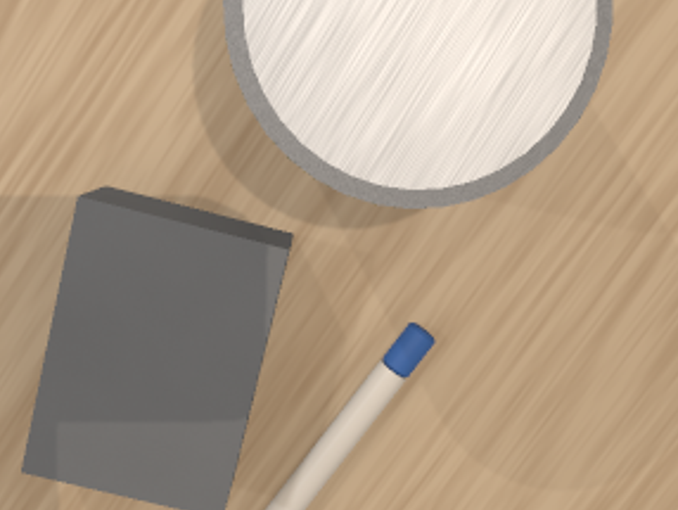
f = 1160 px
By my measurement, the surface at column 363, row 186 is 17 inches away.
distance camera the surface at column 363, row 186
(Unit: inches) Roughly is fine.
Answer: 17 inches
